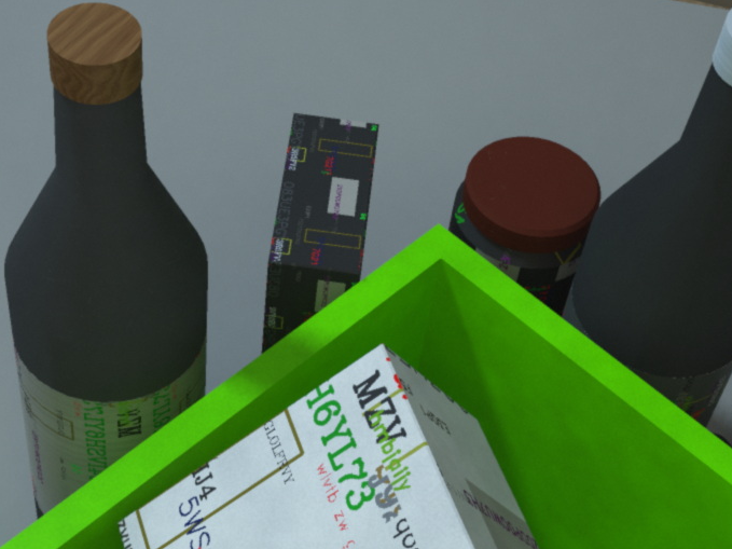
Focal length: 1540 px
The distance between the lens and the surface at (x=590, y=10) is 0.996 meters.
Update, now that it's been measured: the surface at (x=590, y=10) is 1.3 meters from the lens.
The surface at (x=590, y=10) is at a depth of 1.3 meters.
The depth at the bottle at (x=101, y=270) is 0.71 meters.
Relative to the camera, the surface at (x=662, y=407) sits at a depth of 0.76 meters.
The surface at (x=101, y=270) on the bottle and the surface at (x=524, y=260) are 0.267 meters apart.
